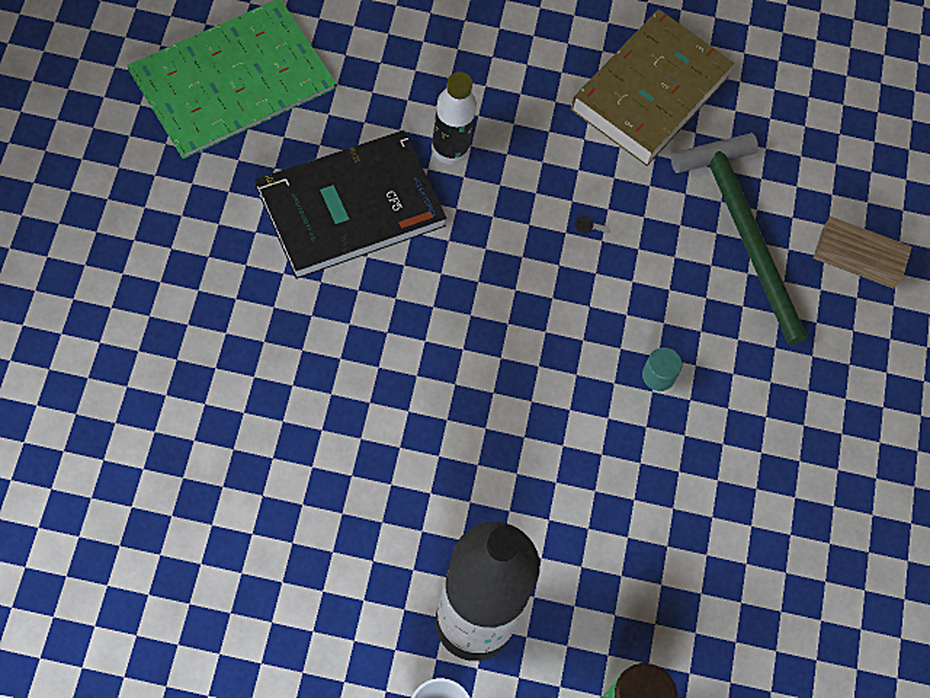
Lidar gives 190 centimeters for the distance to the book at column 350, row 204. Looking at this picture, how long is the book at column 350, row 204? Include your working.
Distance from the camera: about 190.0 cm (as stated)
Edge pixels: (275, 229), (426, 176)
Span in the image = sqrt((426 - 275)^2 + (229 - 176)^2) = 160 px
Focal length: about 1570 px
True span = distance from the camera * span in the image / focal length = 190.0 * 160 / 1570 = 19.4 cm
